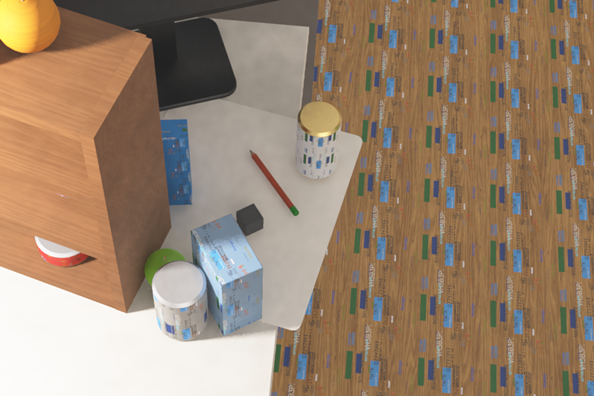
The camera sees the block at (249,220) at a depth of 1.8 m.
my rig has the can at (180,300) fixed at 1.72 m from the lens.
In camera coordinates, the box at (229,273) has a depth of 1.69 m.
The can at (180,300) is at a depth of 1.72 m.
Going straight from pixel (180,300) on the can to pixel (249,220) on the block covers 0.23 m.
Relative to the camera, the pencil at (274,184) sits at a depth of 1.96 m.
